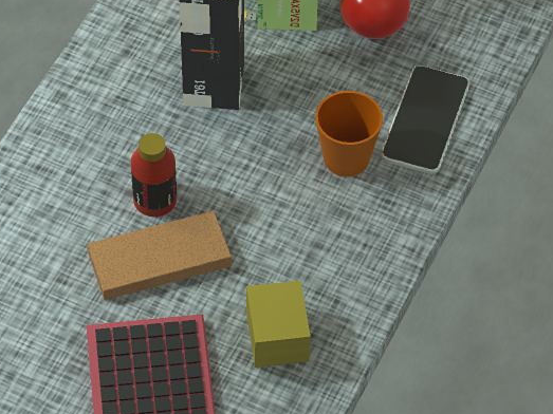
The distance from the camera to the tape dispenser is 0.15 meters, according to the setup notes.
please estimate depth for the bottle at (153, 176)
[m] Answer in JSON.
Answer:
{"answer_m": 2.56}
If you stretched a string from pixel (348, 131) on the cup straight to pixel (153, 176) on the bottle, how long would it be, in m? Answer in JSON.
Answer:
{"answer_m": 0.26}
